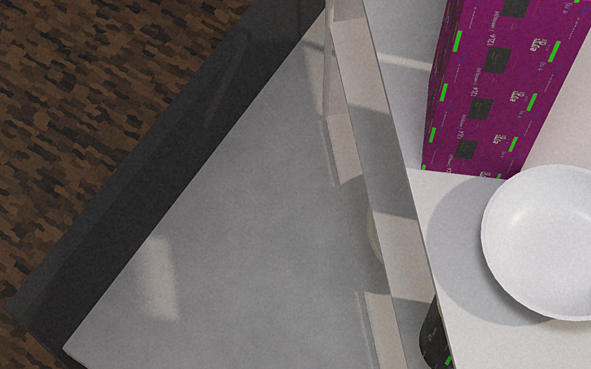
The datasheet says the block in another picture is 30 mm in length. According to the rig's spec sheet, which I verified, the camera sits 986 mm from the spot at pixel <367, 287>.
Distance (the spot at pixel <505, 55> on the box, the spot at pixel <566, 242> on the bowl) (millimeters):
166
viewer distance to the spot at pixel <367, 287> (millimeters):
986
